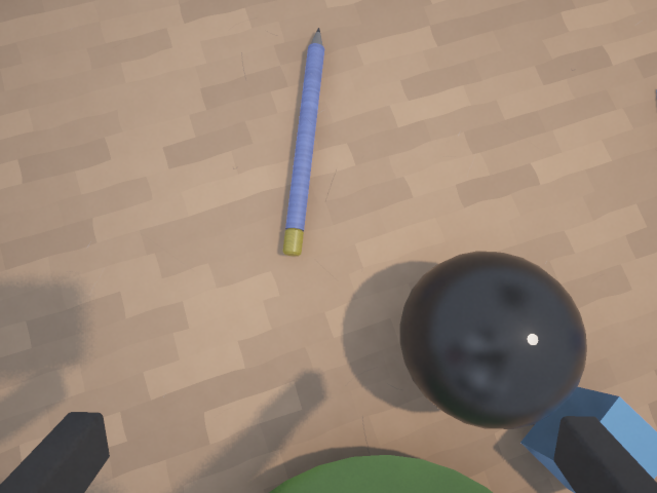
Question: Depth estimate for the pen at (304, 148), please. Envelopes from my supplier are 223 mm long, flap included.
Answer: about 196 mm

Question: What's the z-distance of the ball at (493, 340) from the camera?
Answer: about 128 mm

